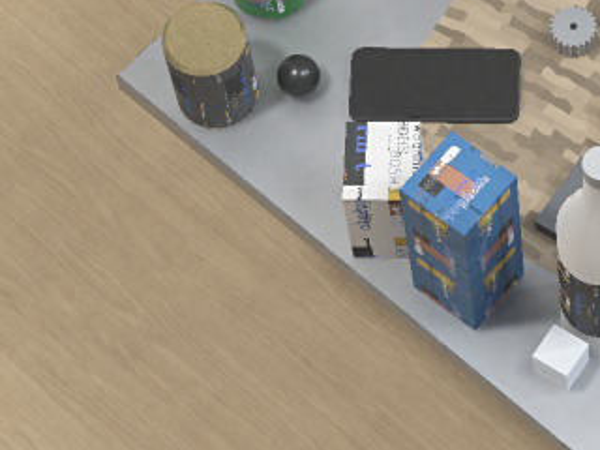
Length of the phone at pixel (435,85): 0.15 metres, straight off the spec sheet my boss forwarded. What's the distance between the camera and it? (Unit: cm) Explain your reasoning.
Actual size = 15.0 cm, as given
Opposite edges: (351, 85), (518, 85)
Size in the image = 518 - 351 = 167 px
Focal length ≈ 3100 px
Depth = focal length * actual size / size in the image = 3100 * 15.0 / 167 = 278.4 cm
